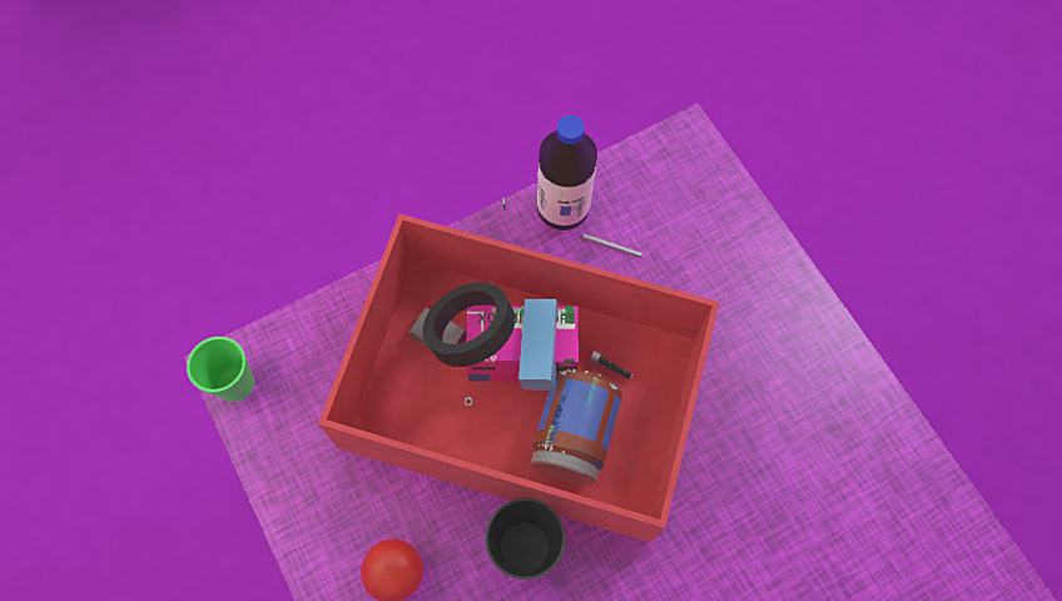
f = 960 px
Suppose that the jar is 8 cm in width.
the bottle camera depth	110 cm
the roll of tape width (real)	10 cm
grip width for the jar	8 cm
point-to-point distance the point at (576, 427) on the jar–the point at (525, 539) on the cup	15 cm
